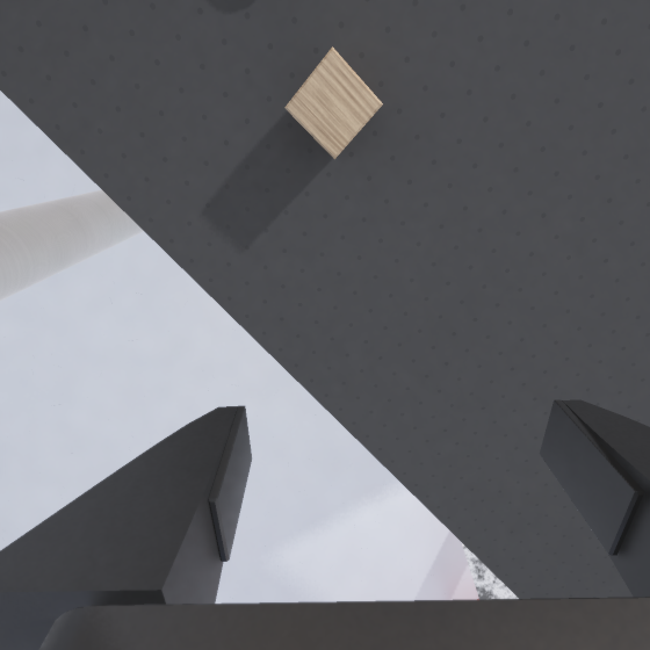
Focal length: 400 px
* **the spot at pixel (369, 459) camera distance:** 1323 mm
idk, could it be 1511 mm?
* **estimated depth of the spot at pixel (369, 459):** 1323 mm
